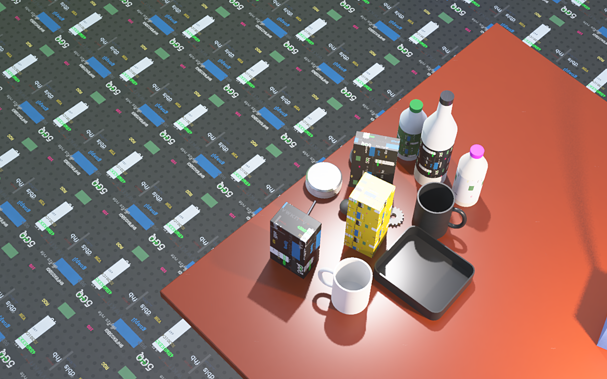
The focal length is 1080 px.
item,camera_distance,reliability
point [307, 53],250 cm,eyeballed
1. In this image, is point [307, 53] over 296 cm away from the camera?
Yes
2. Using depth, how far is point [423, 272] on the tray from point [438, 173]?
24 cm
